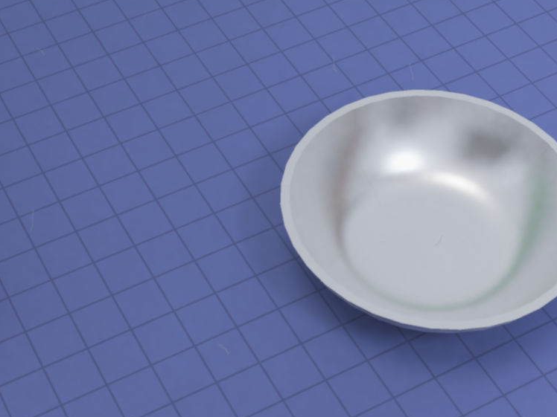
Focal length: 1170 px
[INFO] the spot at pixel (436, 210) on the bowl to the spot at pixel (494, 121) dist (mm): 39
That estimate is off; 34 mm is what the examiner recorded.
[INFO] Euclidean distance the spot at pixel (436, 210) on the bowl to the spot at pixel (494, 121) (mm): 34
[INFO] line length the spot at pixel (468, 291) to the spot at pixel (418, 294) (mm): 15
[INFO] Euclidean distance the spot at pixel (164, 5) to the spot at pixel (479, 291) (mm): 169
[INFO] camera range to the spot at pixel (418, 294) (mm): 355
